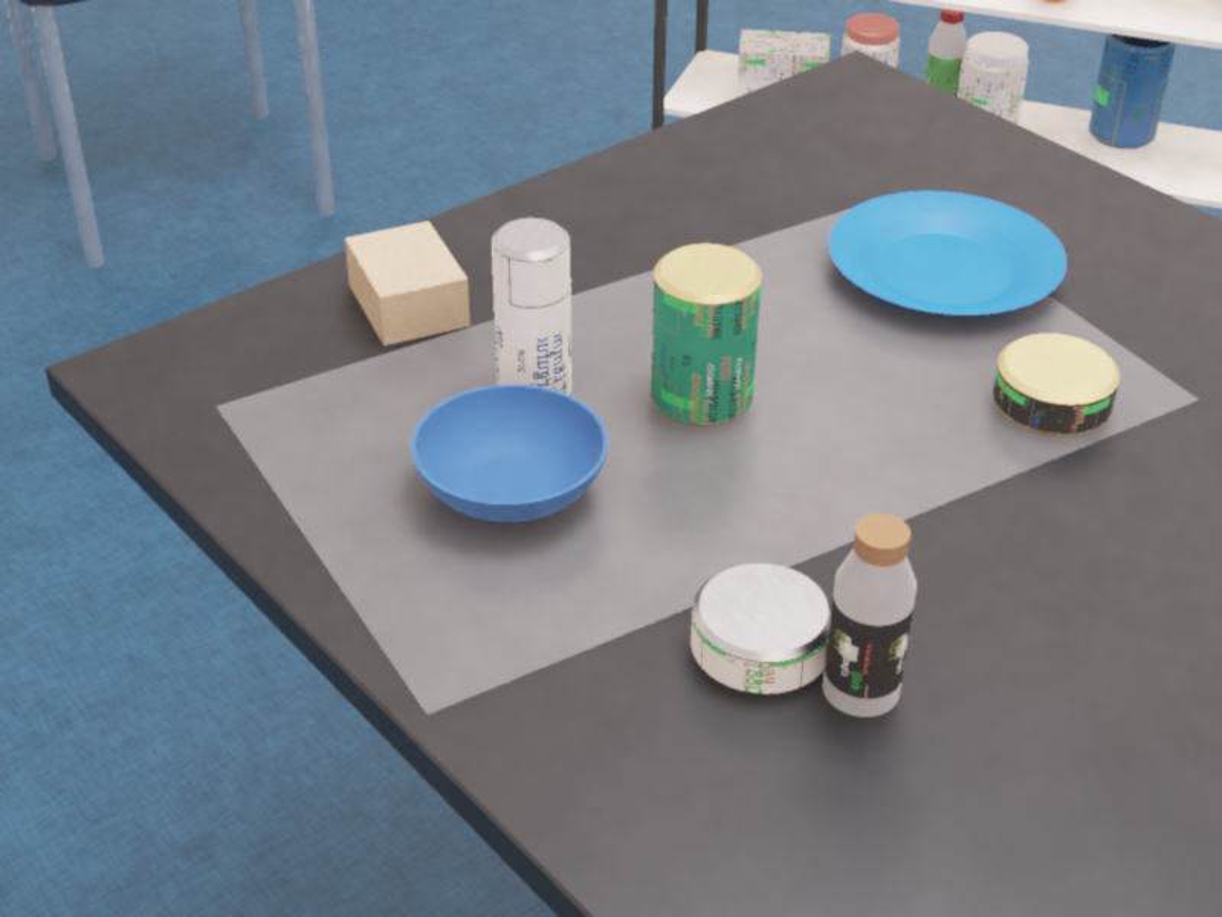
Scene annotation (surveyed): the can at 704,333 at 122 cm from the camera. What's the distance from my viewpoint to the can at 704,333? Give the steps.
Depth = 122.0 cm (your figure)
Answer: 122.0 cm
